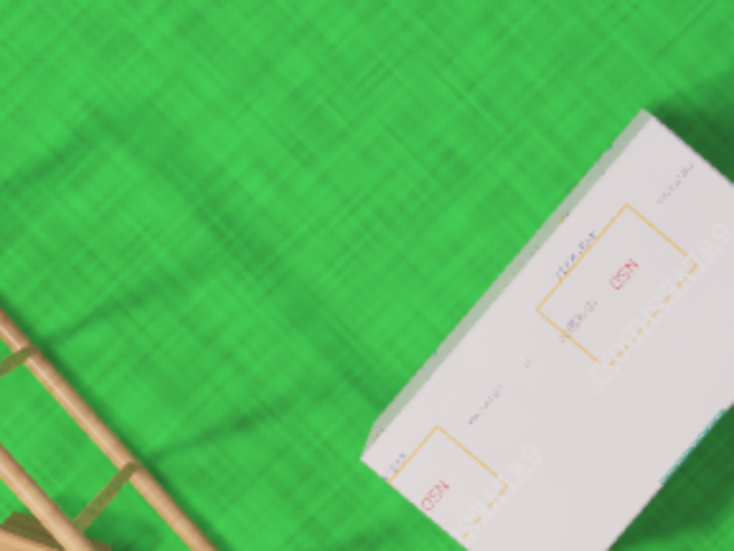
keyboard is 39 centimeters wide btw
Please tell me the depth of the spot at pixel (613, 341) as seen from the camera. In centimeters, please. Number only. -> 79.4
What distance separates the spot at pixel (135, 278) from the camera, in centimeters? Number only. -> 87.3
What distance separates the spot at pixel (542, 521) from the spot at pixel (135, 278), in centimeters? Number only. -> 15.6
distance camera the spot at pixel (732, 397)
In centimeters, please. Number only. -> 79.4
